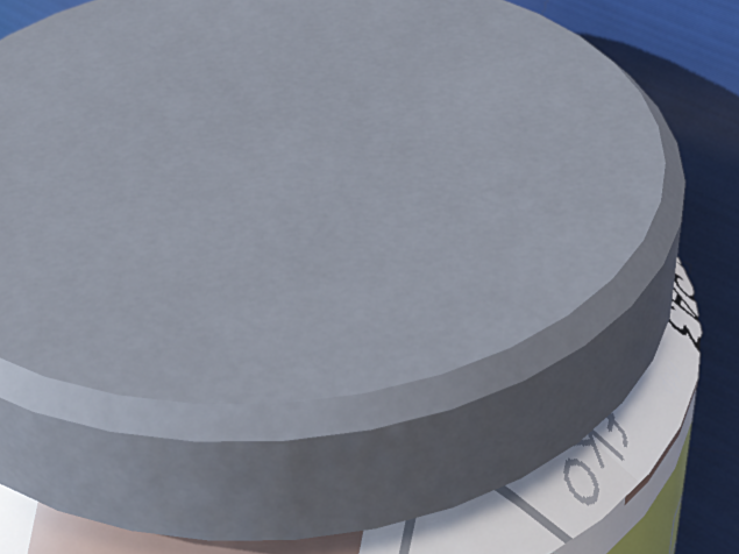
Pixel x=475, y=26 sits 16.2 centimetres from the camera.
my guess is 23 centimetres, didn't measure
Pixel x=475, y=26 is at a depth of 16.2 centimetres.
